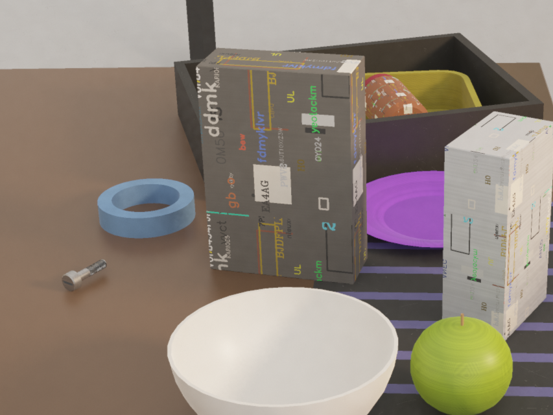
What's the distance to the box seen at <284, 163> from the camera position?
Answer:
120.9 centimeters
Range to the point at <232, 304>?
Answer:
107.7 centimeters
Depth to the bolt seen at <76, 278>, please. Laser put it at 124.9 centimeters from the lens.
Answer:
124.9 centimeters
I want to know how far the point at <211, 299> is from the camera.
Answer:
122.9 centimeters
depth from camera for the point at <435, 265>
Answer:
127.3 centimeters
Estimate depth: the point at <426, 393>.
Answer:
100.8 centimeters
